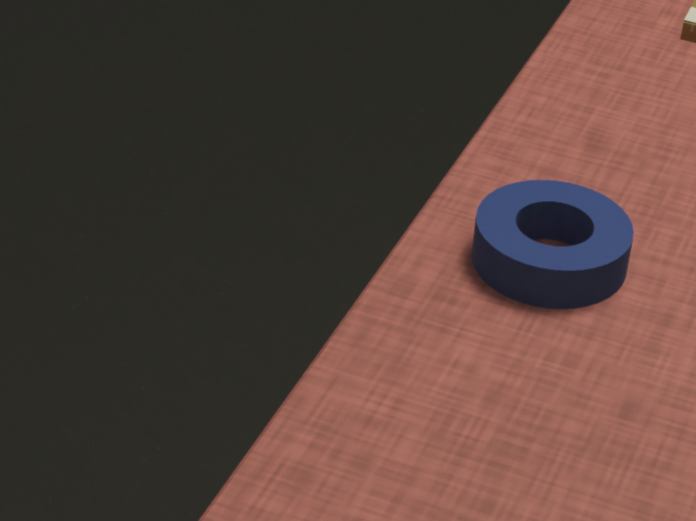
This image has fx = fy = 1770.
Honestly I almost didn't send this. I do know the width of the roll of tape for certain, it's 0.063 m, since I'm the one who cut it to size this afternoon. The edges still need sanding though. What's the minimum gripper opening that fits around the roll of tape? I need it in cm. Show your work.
Physical size = 6.3 cm (as stated)
Answer: 6.3 cm
